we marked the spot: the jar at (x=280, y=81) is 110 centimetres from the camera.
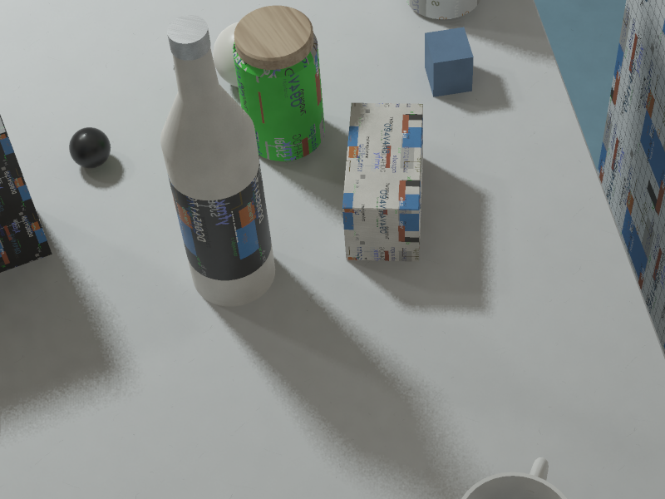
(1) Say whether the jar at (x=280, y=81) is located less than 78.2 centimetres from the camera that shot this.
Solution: Nope.
